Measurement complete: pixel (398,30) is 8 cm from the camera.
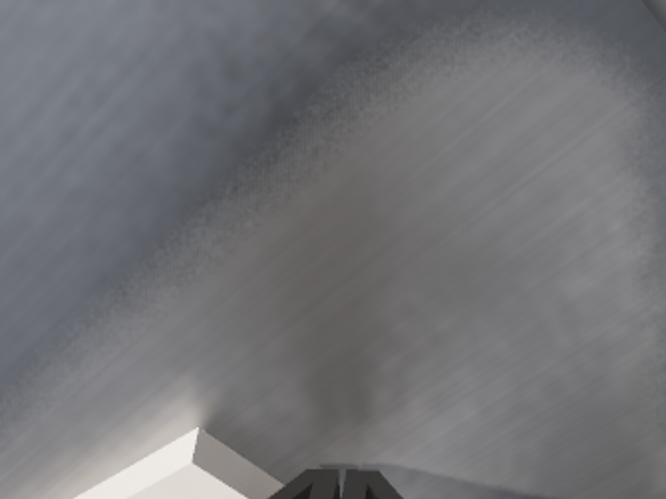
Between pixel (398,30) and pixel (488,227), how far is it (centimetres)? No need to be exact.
3 cm
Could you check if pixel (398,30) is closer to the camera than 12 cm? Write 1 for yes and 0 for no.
1
